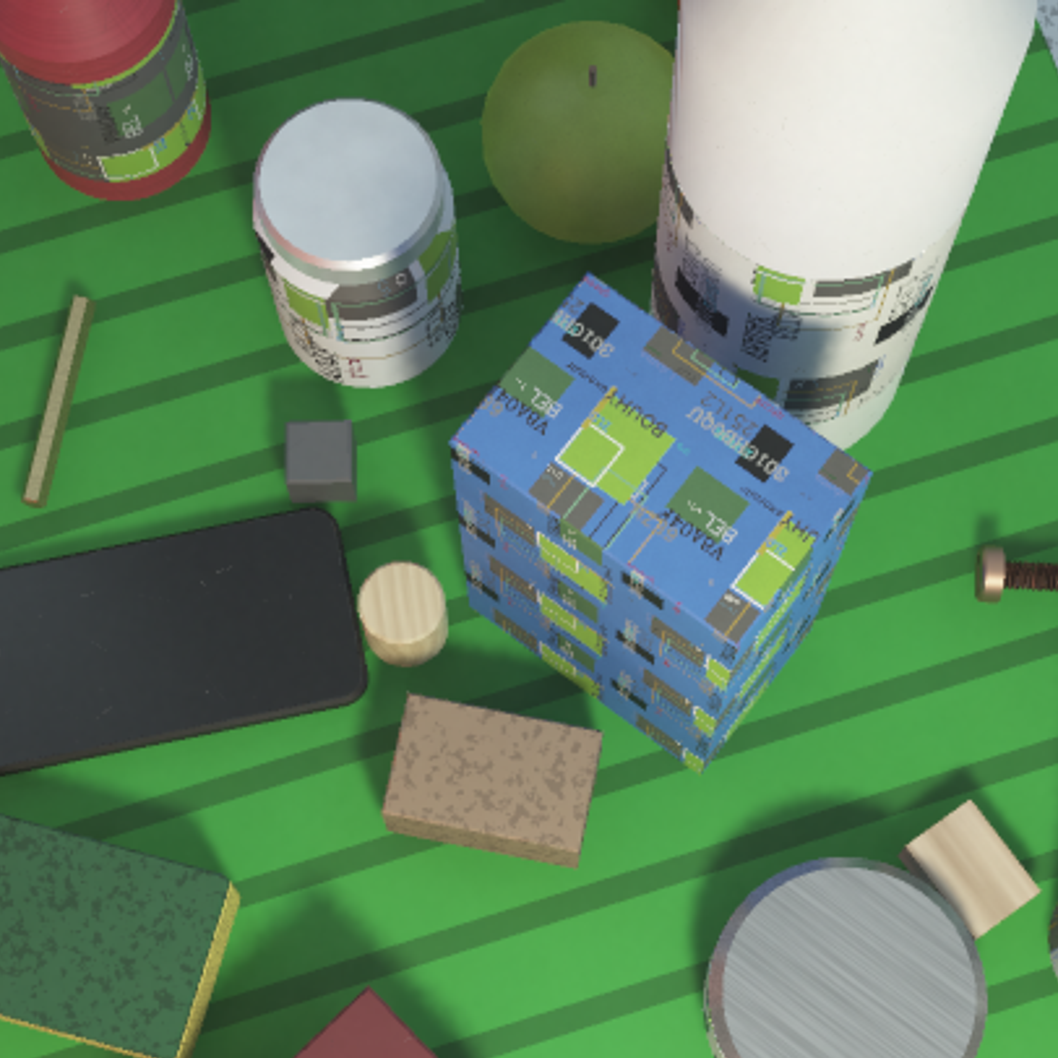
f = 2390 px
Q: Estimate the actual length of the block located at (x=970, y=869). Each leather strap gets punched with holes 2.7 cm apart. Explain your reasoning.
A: Depth: about 75.1 cm
Endpoints: (934, 828), (1004, 919)
Apparent size = sqrt((1004 - 934)^2 + (919 - 828)^2) = 115 px
Actual size = depth * apparent size / focal length = 75.1 * 115 / 2390 = 3.6 cm
